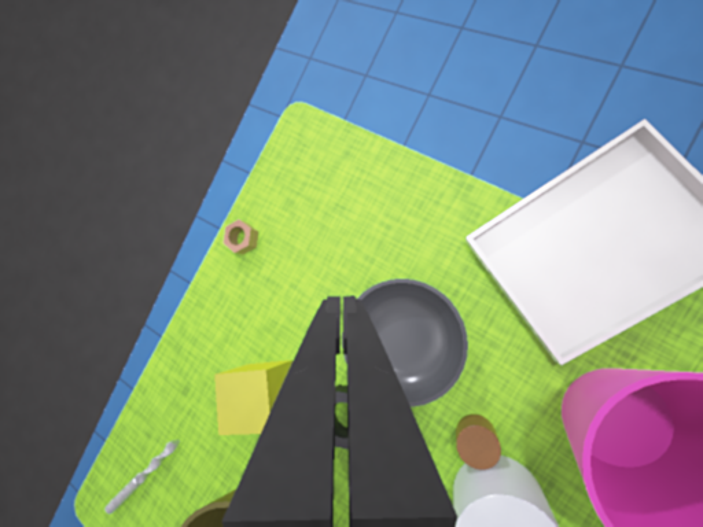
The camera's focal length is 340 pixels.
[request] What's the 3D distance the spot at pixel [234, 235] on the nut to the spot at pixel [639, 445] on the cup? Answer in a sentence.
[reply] I get 32.7 centimetres.
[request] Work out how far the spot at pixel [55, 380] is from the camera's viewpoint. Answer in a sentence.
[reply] It's about 140.3 centimetres away.
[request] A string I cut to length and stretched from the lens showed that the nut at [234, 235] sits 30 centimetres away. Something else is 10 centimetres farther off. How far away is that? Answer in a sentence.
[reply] That would be 40 centimetres.
